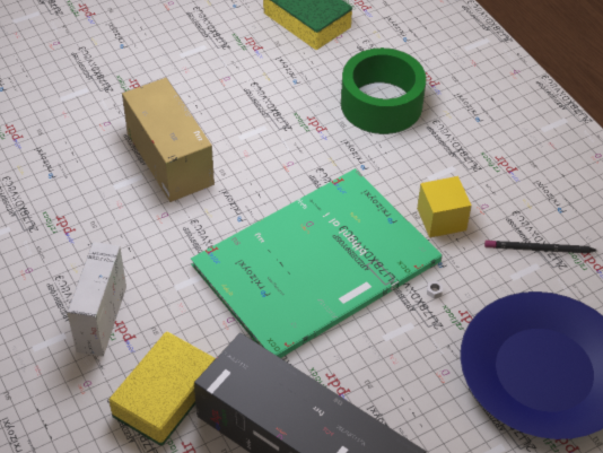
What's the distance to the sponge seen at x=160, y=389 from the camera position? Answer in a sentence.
The depth of the sponge seen at x=160, y=389 is 46.2 in.
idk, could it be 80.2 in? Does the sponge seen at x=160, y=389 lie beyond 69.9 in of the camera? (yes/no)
no
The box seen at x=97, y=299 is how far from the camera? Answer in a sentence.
Relative to the camera, the box seen at x=97, y=299 sits at a depth of 46.9 in.
